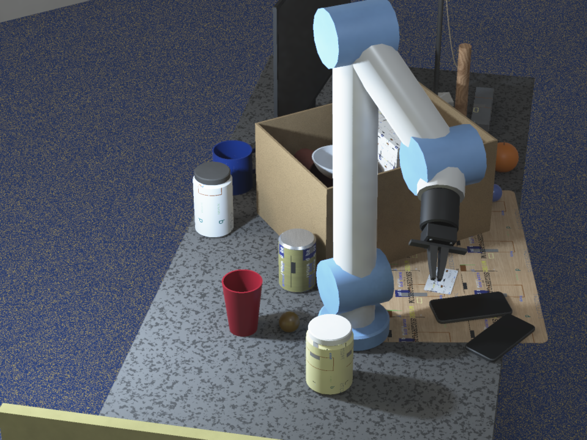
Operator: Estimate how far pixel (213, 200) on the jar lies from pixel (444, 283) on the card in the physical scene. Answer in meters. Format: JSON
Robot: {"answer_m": 0.5}
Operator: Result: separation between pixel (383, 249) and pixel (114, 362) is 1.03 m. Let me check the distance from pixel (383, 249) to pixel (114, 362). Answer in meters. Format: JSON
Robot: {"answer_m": 1.03}
